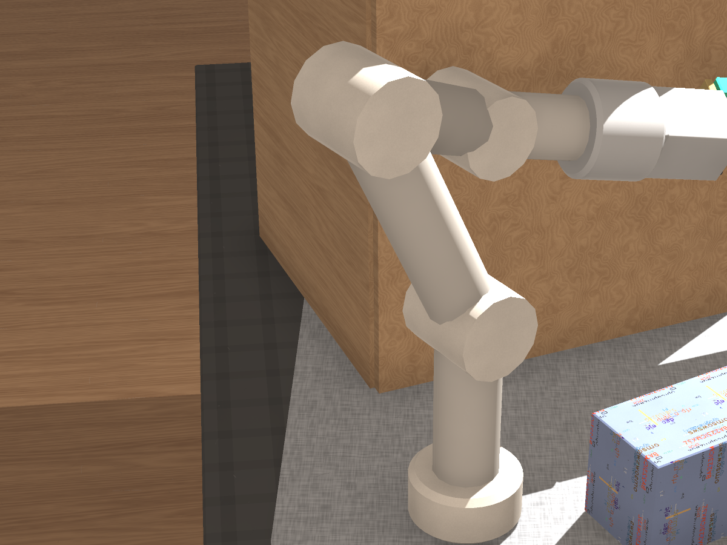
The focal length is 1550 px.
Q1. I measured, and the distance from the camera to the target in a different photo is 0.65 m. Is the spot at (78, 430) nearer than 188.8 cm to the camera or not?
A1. Nope.

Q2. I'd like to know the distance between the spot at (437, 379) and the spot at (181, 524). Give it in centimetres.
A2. Around 129.1 cm.

